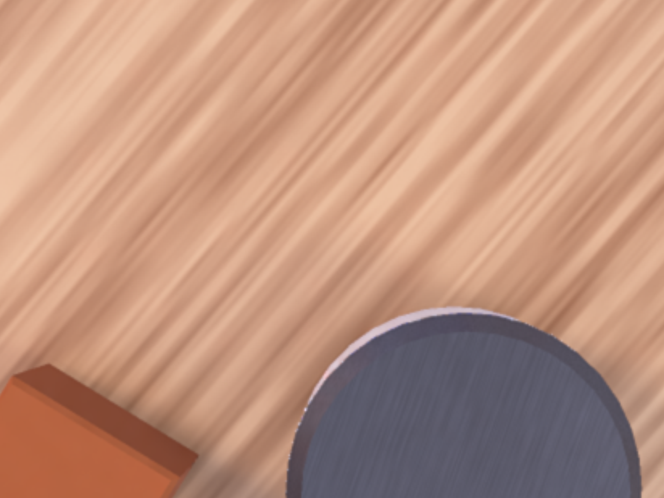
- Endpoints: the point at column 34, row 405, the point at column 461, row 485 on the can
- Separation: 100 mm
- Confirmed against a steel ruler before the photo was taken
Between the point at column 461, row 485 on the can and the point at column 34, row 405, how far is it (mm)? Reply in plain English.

Straight-line distance, the point at column 461, row 485 on the can to the point at column 34, row 405: 100 mm.

